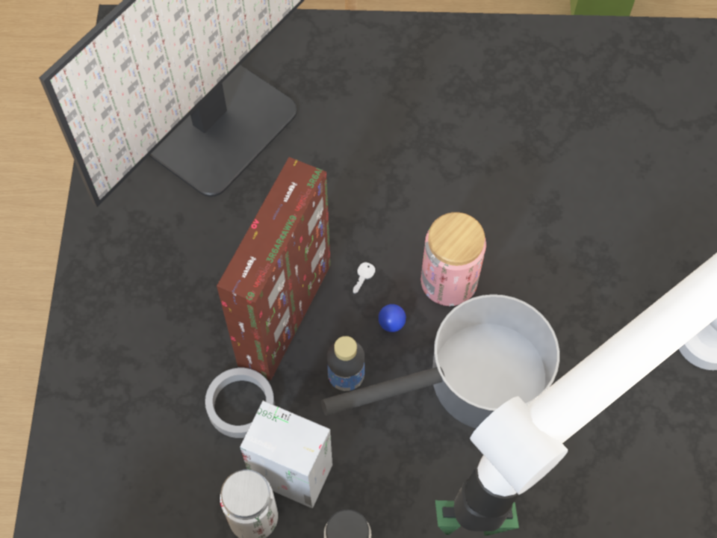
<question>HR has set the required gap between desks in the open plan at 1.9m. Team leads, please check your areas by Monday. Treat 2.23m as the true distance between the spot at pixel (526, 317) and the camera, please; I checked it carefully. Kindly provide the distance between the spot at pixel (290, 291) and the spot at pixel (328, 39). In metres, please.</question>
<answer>0.75m</answer>
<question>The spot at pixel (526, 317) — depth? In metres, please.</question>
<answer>2.23m</answer>
